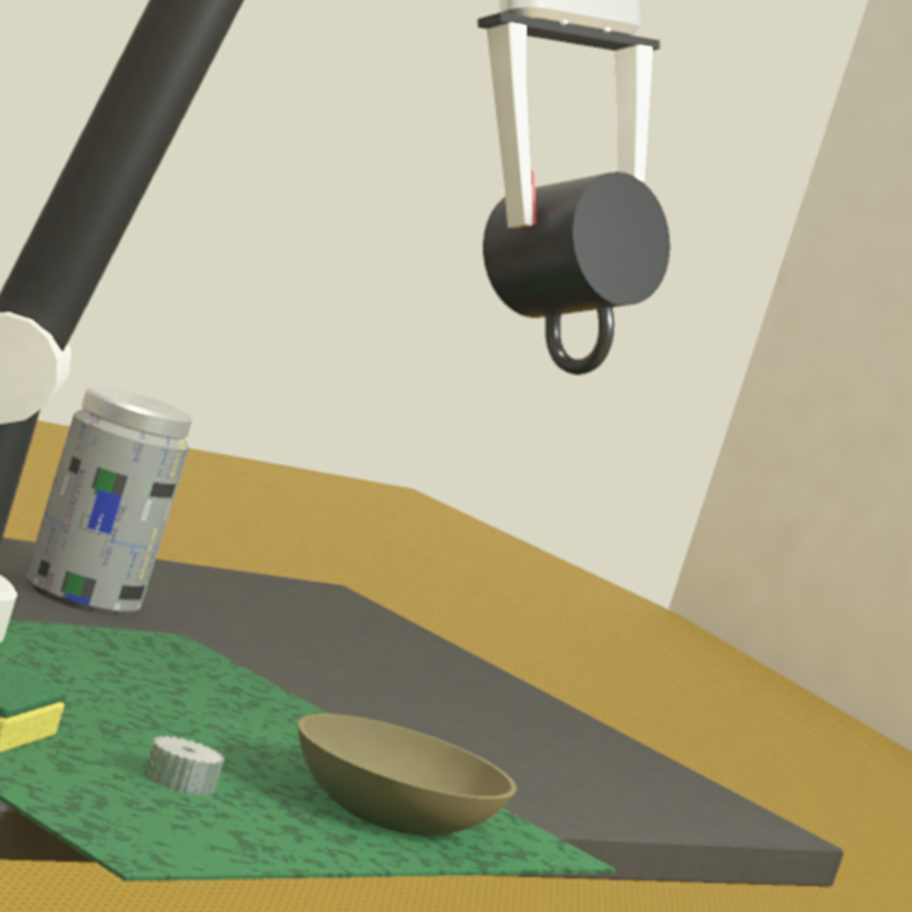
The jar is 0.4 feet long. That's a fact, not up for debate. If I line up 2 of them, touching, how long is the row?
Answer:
0.8 feet
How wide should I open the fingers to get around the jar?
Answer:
0.2 feet
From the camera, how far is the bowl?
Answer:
4 feet
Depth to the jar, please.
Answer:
4.6 feet
